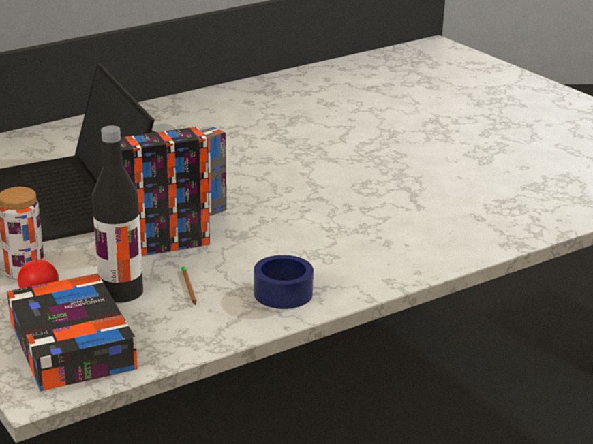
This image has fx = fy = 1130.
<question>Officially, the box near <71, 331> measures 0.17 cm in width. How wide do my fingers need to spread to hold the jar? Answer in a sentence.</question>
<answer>It's about 0.07 meters across.</answer>
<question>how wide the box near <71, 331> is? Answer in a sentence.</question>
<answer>About 0.17 meters, going by the photo. Is 0.17 cm a typo?</answer>
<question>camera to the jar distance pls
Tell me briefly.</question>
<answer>Somewhere near 1.93 meters.</answer>
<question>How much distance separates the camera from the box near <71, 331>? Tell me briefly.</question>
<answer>1.73 meters from the camera.</answer>
